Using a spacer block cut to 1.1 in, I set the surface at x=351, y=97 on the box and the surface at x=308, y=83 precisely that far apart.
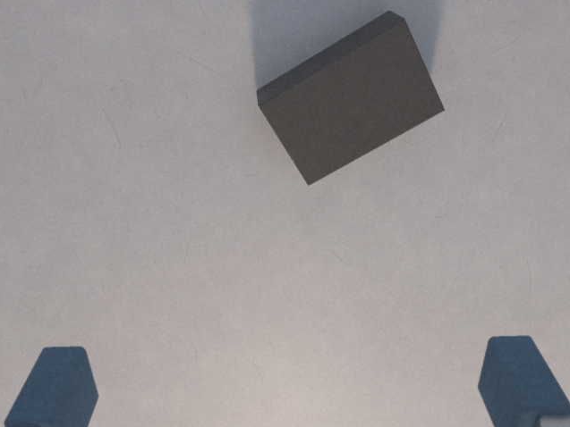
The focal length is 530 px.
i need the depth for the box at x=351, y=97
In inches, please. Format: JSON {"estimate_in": 12.7}
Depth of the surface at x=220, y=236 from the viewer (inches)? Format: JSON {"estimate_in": 15.8}
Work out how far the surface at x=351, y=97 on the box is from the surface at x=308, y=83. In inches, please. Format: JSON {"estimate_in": 1.1}
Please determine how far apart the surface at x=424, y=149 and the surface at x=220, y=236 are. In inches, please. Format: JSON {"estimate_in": 6.4}
